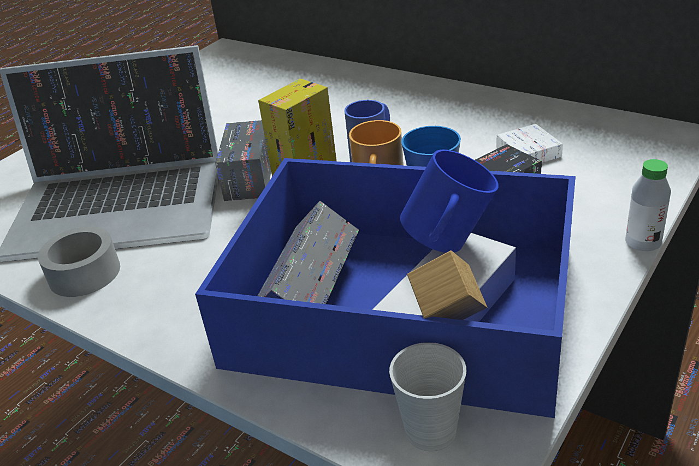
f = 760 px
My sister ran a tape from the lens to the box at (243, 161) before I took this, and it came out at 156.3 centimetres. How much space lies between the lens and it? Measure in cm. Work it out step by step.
Distance ≈ 156.3 cm (given)
So the depth is 156.3 cm.
